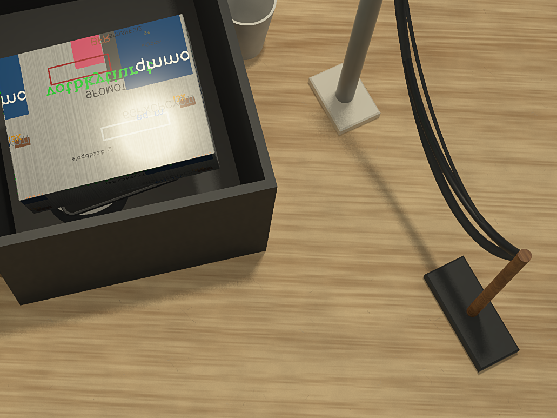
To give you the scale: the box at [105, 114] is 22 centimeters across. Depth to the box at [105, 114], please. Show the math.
Real span = 22.0 cm (as stated)
Opposite edges: (8, 138), (201, 91)
Apparent span = sqrt((201 - 8)^2 + (138 - 91)^2) = 199 px
Focal length ≈ 1080 px
Distance from the camera = focal length * real span / apparent span = 1080 * 22.0 / 199 = 119.4 cm
